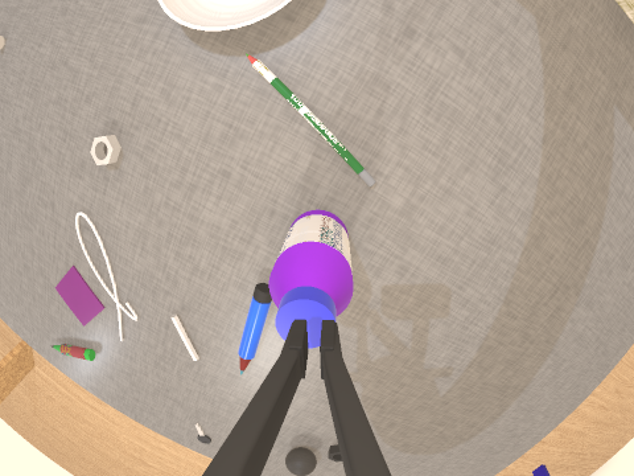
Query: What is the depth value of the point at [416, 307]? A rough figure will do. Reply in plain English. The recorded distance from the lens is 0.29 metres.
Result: Seen from the camera, the point at [416, 307] lies at a depth of 0.29 metres.
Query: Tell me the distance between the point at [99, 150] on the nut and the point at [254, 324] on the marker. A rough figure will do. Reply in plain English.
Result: Taking depth into account, the point at [99, 150] on the nut and the point at [254, 324] on the marker are 0.22 metres apart.
